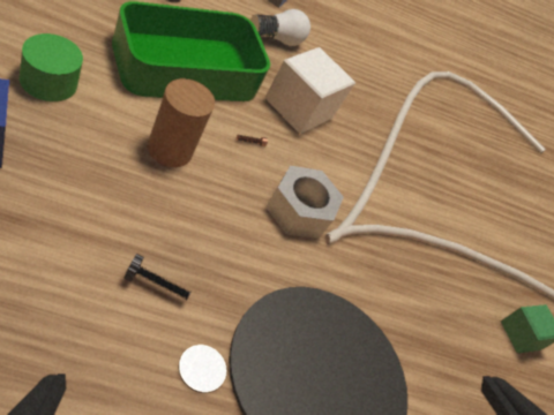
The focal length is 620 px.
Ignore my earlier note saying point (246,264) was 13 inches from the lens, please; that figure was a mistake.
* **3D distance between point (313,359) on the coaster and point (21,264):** 6.2 inches
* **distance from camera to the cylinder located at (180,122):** 13.7 inches
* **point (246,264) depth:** 14 inches
